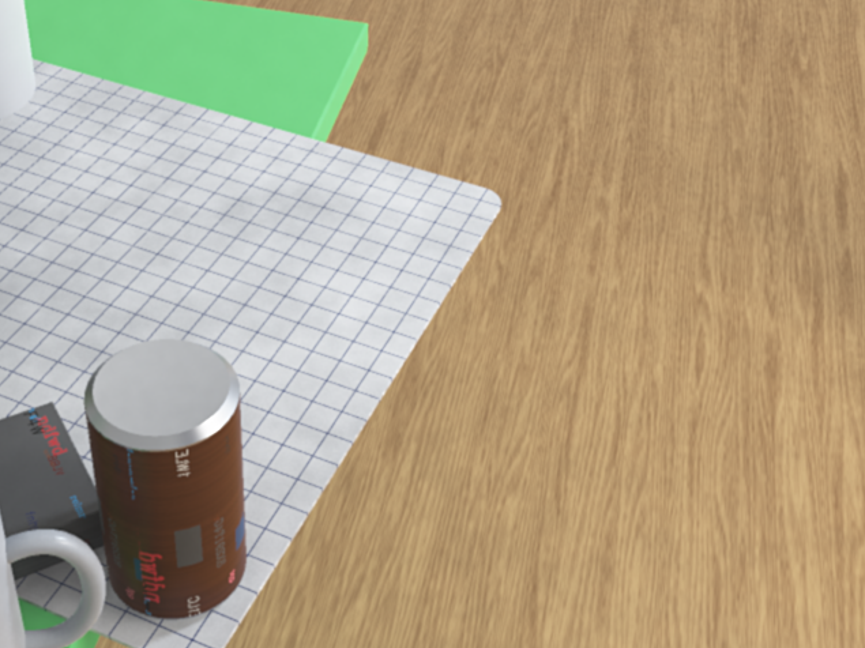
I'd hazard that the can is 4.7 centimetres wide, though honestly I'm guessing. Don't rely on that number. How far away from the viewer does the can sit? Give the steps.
Actual span ≈ 6.3 cm
Edge pixels: (96, 482), (243, 476)
Apparent span = √((243 − 96)² + (482 − 476)²) = 147 px
Focal length ≈ 1350 px
Depth = focal length × actual span ÷ apparent span = 1350 × 6.3 ÷ 147 = 57.9 cm
